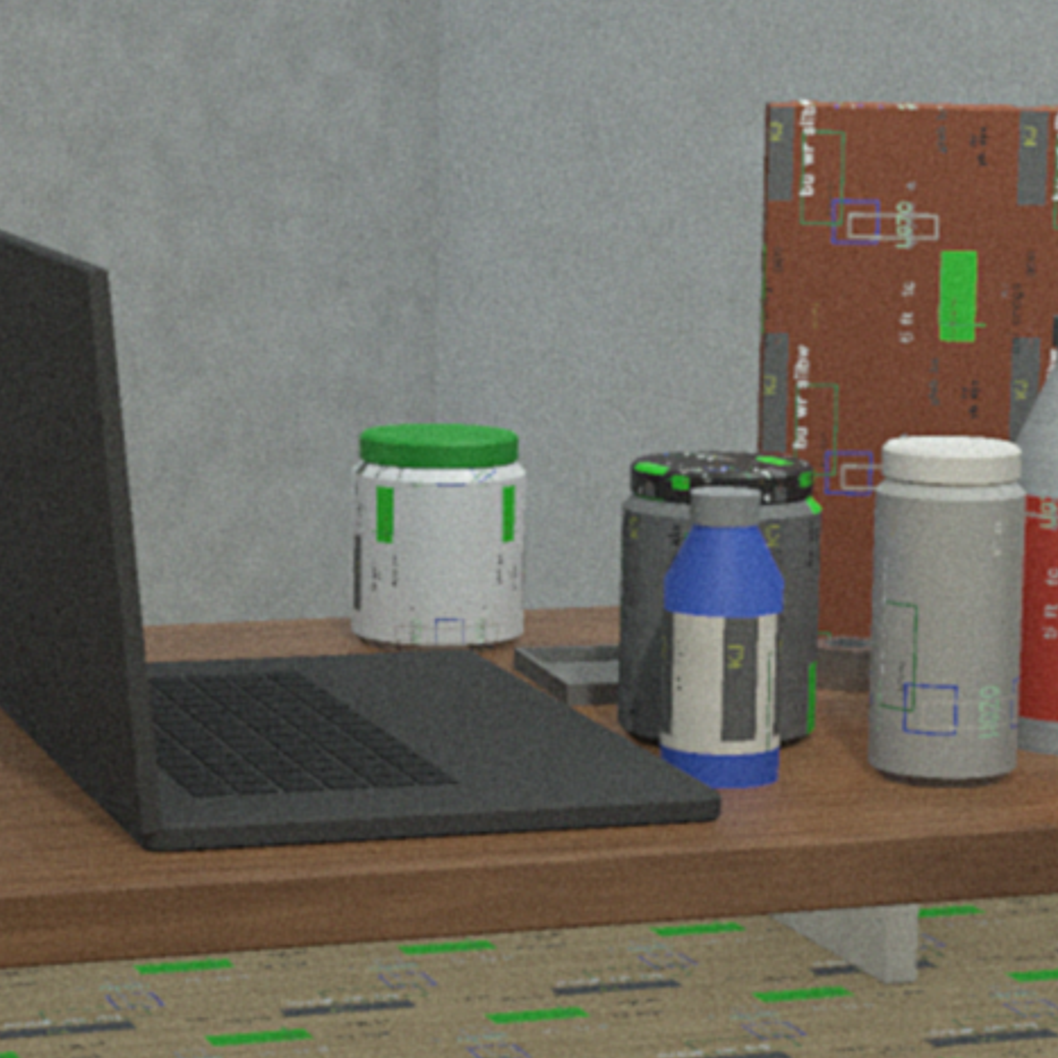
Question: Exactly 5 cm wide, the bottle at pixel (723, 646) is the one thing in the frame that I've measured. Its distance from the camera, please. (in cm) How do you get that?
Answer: True size ≈ 5.0 cm (as stated)
Opposite edges: (664, 636), (780, 639)
Size in pixels = √((780 − 664)² + (639 − 636)²) = 116 px
Focal length ≈ 3990 px
Depth = focal length × true size ÷ size in pixels = 3990 × 5.0 ÷ 116 = 172.0 cm
